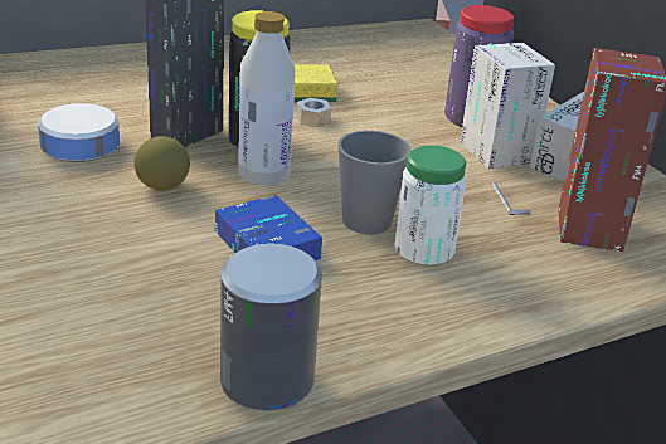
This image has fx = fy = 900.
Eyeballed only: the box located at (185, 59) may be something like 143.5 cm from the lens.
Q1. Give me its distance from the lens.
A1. 98.8 cm

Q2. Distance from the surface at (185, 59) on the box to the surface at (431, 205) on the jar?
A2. 34.2 cm

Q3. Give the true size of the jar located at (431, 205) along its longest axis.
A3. 11.4 cm

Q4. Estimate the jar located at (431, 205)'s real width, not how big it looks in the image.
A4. 5.7 cm

